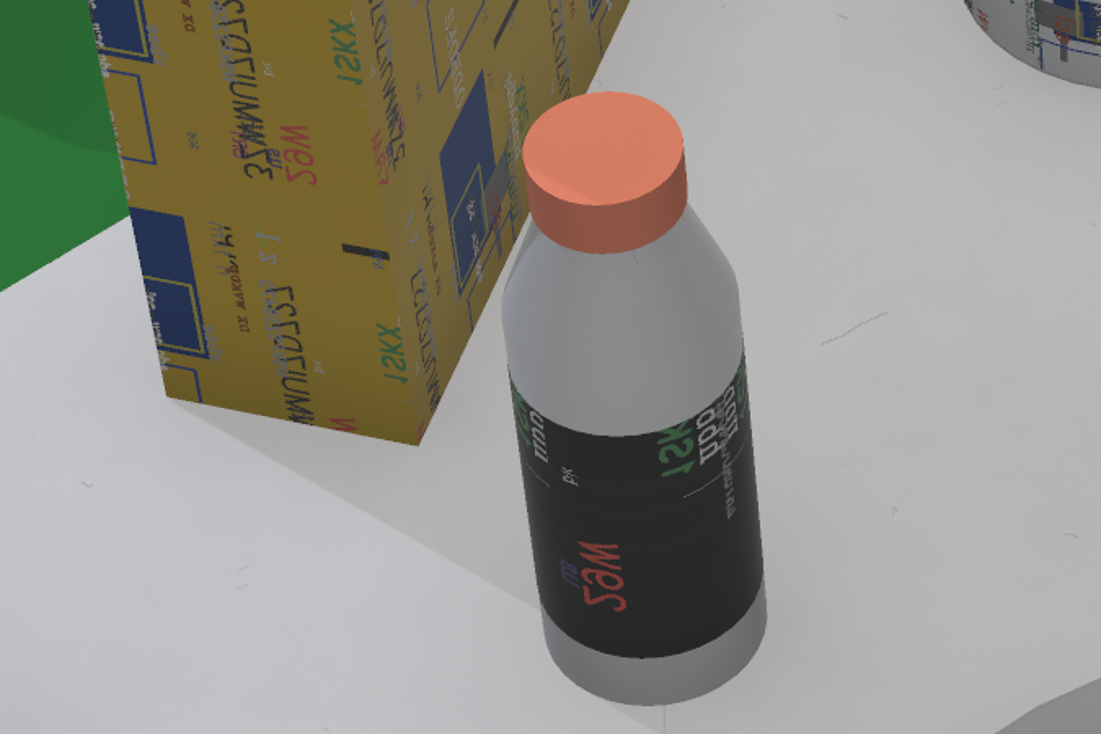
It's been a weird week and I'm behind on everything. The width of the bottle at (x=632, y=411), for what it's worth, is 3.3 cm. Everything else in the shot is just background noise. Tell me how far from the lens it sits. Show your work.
Actual size ≈ 3.3 cm, as given
Opposite edges: (514, 410), (746, 386)
Size in pixels = √((746 - 514)² + (410 - 386)²) = 233 px
Focal length ≈ 5580 px
Distance from the camera = focal length · actual size / size in pixels = 5580 · 3.3 / 233 = 79.0 cm
